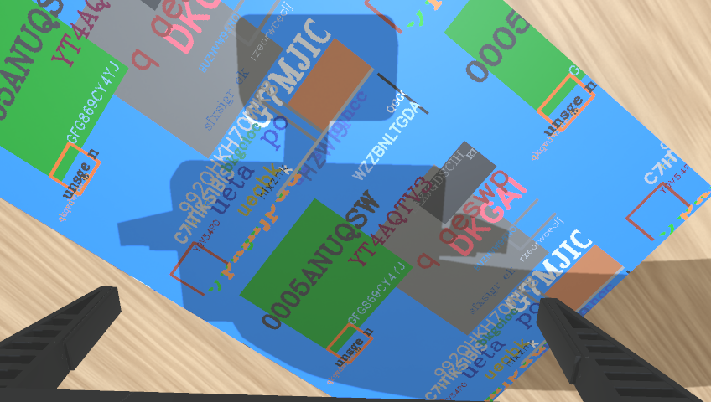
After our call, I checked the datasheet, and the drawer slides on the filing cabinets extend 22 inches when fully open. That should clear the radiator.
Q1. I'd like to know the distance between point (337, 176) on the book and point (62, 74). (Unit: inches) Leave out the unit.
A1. 3.9

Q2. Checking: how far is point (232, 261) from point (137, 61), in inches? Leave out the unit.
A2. 3.1

